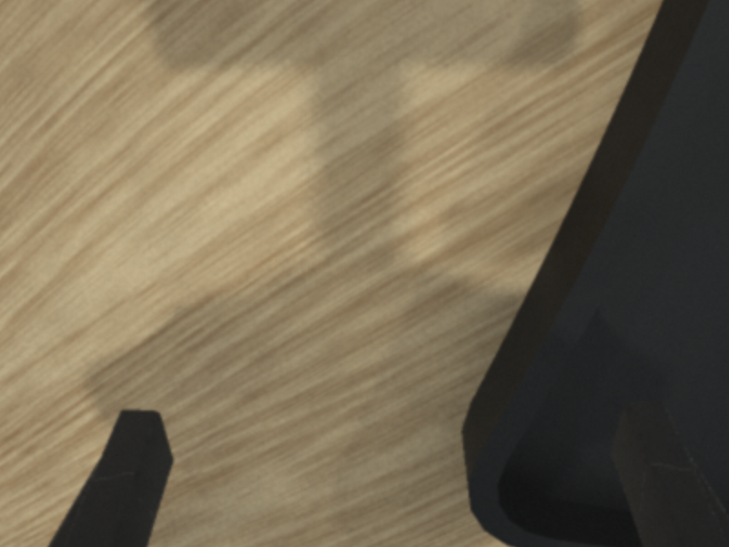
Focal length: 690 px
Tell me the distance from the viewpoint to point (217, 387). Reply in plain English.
It's roughly 14.3 centimetres from the lens.

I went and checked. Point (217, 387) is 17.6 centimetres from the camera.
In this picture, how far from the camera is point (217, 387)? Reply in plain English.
That's given as 17.6 centimetres.

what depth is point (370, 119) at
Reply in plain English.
It's 13.9 centimetres away.

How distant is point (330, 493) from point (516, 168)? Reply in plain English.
It comes to 10.9 centimetres.

